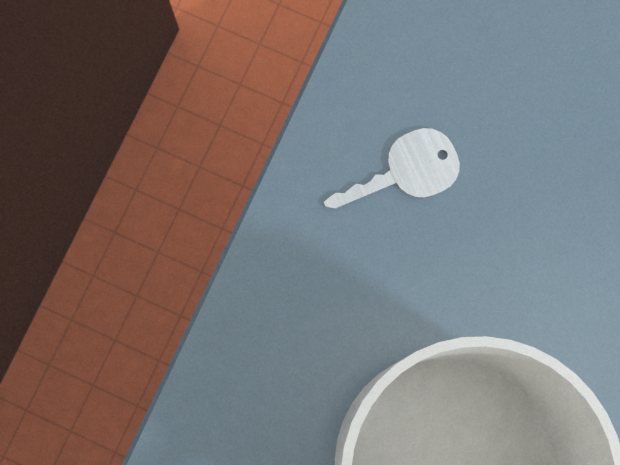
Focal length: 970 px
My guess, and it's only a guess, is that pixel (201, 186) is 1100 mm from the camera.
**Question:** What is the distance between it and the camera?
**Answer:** Estimated at 1117 mm.

